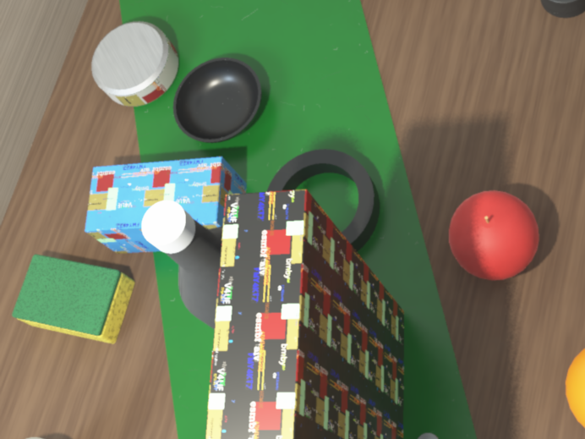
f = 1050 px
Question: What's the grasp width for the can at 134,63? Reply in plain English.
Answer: The true width of the can at 134,63 is 83 mm.

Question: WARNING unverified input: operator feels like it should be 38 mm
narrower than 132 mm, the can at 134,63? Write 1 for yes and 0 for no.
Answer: 1

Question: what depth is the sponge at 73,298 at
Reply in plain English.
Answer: The distance between the lens and the sponge at 73,298 is 973 mm.

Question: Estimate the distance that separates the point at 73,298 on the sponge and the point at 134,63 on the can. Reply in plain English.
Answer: The point at 73,298 on the sponge and the point at 134,63 on the can are 243 mm apart.

